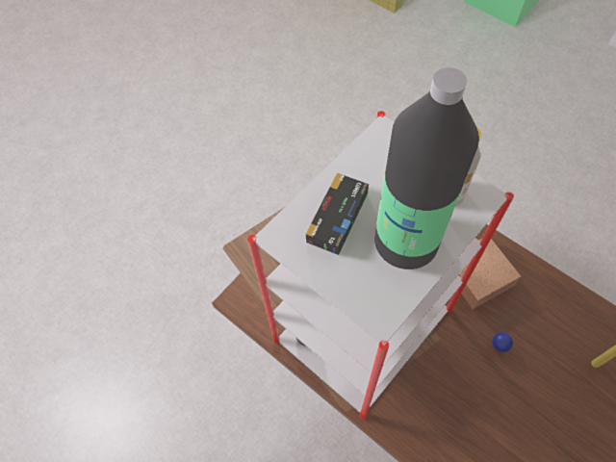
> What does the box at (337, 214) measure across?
Something like 5.2 centimeters.
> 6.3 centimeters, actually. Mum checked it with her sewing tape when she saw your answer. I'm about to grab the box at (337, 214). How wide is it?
The answer is 6.3 centimeters.
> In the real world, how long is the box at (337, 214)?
13.5 centimeters.
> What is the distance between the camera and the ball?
139.5 centimeters from the camera.
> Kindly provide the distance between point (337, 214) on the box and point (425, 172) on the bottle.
27.7 centimeters
